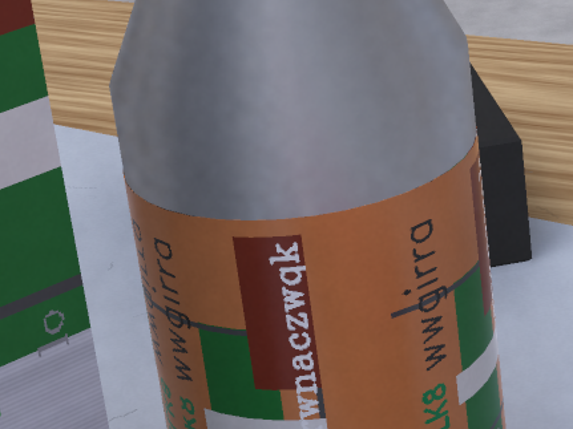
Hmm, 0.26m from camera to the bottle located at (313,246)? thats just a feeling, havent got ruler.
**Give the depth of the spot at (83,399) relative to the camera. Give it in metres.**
approx. 0.261m

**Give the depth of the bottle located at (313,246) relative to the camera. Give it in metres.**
approx. 0.292m

